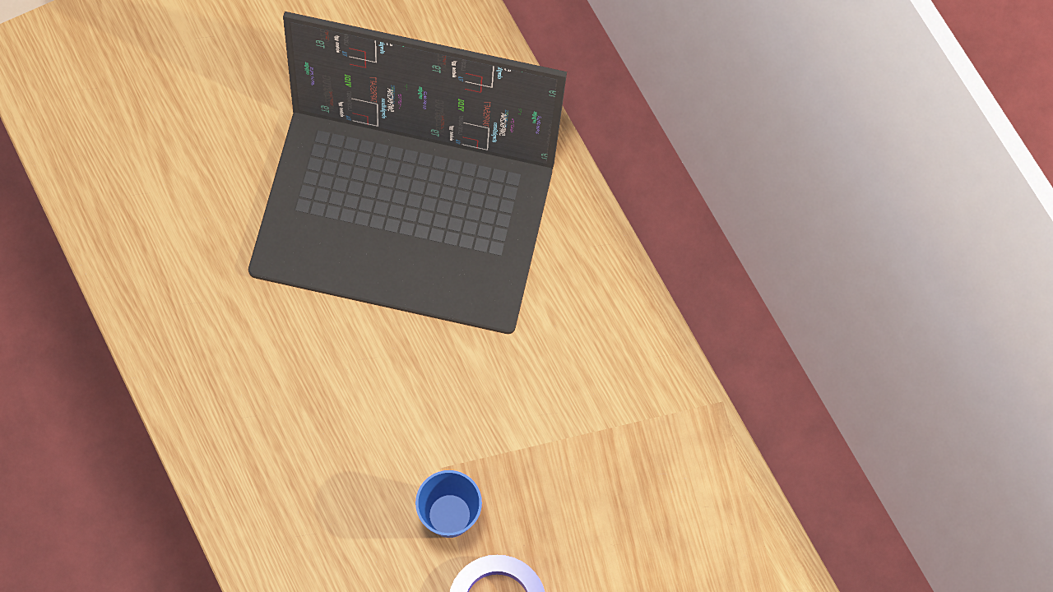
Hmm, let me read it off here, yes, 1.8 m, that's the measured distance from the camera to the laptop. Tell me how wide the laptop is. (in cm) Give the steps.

Depth ≈ 180.0 cm (given)
Edge pixels: (283, 148), (543, 204)
Size in the image = √((543 - 283)² + (204 - 148)²) = 266 px
Focal length ≈ 1790 px
Actual size = depth × size in the image / focal length = 180.0 × 266 / 1790 = 26.7 cm
